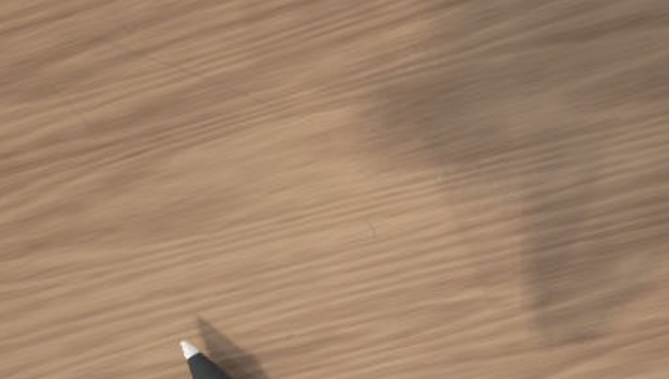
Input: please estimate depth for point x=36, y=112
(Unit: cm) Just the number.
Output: 20.4
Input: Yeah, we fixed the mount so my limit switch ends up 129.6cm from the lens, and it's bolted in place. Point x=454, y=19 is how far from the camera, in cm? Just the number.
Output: 16.6
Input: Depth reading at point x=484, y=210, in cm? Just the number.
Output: 16.3
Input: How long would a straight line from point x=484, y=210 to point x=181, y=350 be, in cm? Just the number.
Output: 9.4
